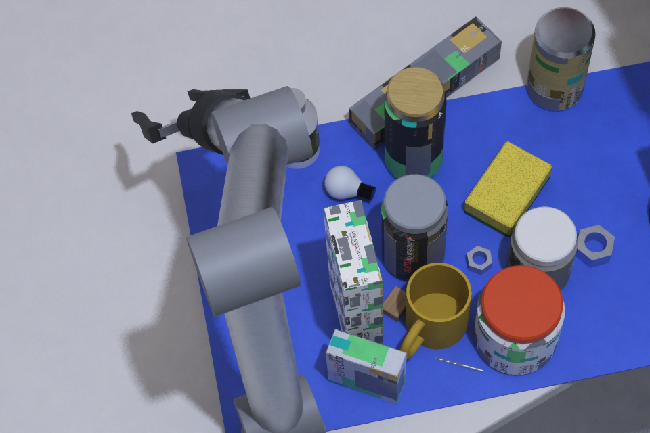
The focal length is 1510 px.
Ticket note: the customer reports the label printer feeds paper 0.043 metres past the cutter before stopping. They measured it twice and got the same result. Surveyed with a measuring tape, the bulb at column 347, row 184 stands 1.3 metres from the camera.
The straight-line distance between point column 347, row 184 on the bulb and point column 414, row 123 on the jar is 0.1 metres.
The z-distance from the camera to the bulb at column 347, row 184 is 1.3 metres.
